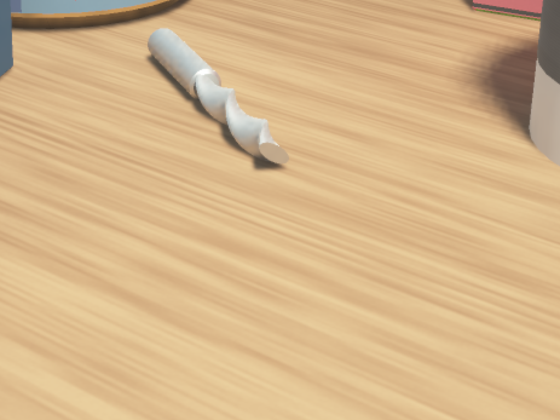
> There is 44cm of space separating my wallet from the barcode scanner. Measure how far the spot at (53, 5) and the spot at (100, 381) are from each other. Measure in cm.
15cm
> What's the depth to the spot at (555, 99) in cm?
25.2cm
